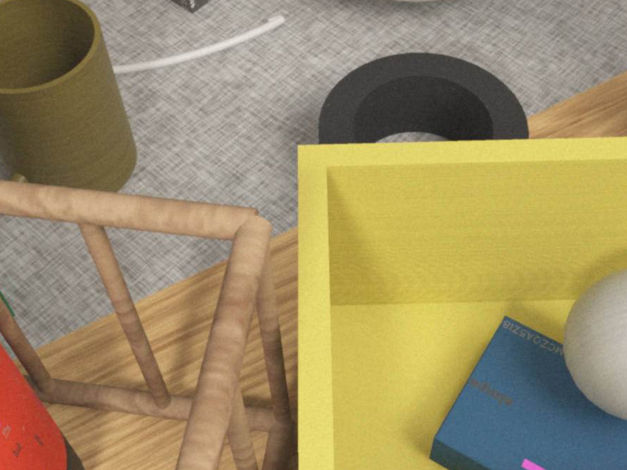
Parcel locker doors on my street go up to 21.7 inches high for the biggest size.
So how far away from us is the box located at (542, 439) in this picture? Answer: 15.3 inches
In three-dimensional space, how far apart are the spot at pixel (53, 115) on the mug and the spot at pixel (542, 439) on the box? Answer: 11.2 inches
